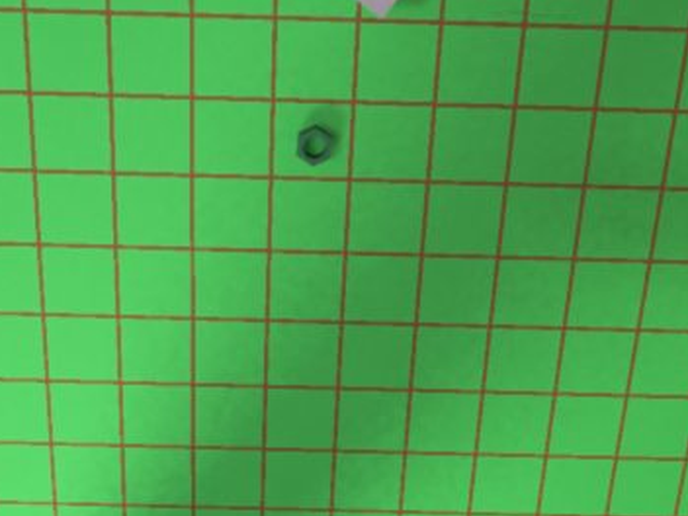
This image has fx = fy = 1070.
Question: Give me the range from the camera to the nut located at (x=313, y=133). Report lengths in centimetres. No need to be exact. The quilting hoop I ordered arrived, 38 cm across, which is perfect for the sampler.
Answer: The z-distance from the camera to the nut located at (x=313, y=133) is 40 cm.

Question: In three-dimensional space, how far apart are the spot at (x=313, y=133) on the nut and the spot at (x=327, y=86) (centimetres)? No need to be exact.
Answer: As the crow flies, the spot at (x=313, y=133) on the nut to the spot at (x=327, y=86) is 2 cm.

